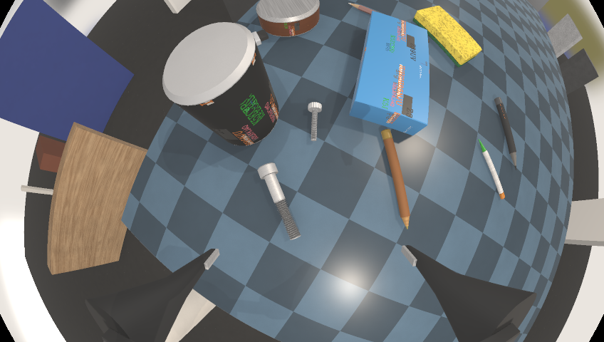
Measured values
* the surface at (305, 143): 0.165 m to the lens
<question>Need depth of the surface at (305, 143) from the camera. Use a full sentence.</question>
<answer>The camera sees the surface at (305, 143) at a depth of 0.165 m.</answer>
